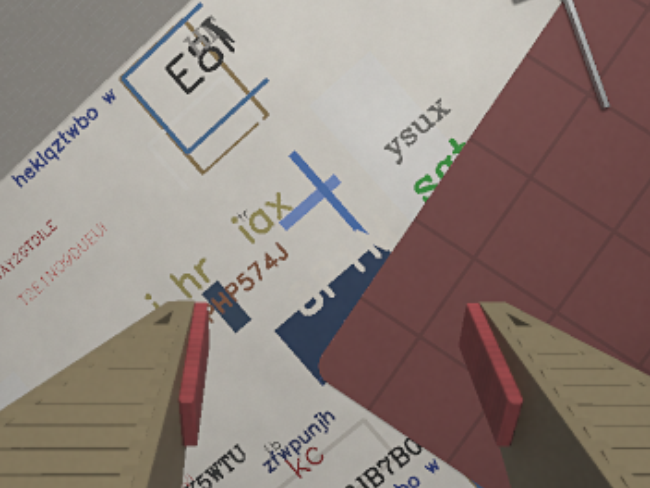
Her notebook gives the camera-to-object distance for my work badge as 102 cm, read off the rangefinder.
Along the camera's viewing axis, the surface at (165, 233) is 34 cm out.
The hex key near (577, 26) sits 32 cm from the camera.
